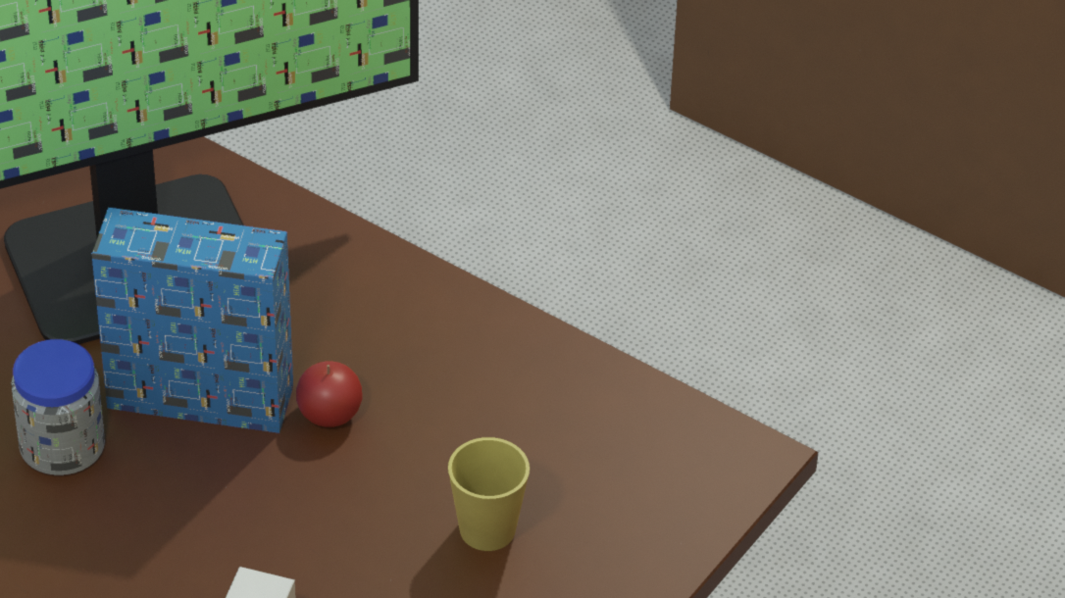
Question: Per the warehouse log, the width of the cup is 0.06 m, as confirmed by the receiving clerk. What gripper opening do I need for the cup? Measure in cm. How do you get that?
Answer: Real size ≈ 6.0 cm (your figure)
There's nothing to calculate: the width is 6.0 cm.
